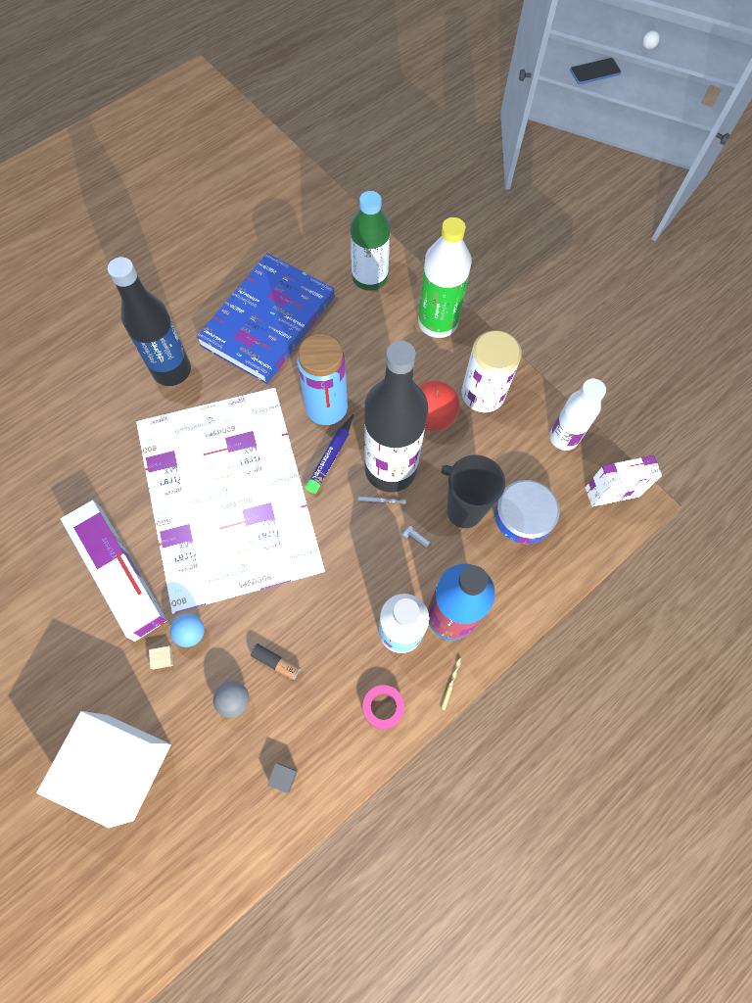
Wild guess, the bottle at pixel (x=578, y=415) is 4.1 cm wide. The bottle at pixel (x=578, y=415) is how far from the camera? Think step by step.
Real size: about 4.3 cm
Edges: (565, 405), (592, 423)
Apparent size = sqrt((592 - 565)^2 + (423 - 405)^2) = 32 px
Focal length: about 680 px
Depth = focal length * real size / apparent size = 680 * 4.3 / 32 = 91.4 cm
